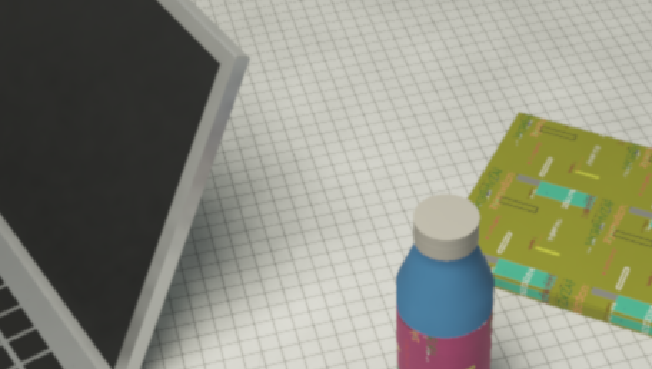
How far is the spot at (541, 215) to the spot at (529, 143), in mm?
Roughly 63 mm.
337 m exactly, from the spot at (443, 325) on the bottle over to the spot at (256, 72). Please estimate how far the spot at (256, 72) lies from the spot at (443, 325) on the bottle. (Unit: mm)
That 337 m doesn't fit this picture. I'd estimate 337 mm.
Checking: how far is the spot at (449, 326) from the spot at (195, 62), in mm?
Roughly 171 mm.
